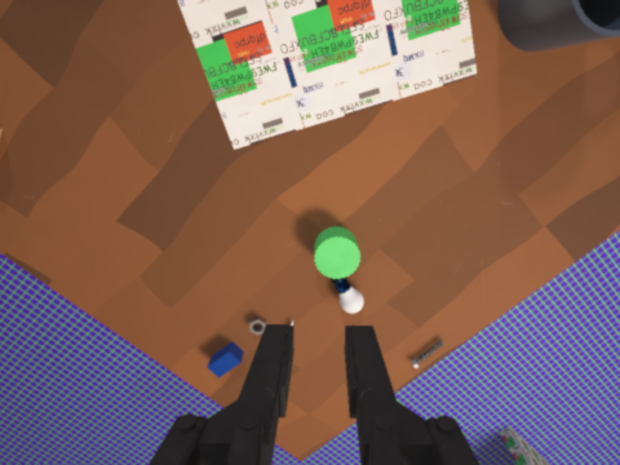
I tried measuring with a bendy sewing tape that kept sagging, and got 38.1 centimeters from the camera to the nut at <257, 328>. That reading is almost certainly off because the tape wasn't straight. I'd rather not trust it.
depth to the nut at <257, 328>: 37.6 centimeters
